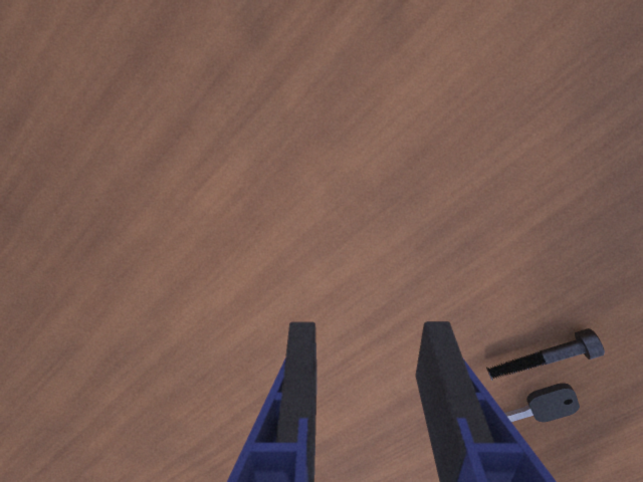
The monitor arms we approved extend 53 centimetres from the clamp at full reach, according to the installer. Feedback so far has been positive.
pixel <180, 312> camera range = 16.5 centimetres
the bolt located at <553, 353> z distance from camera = 16.5 centimetres
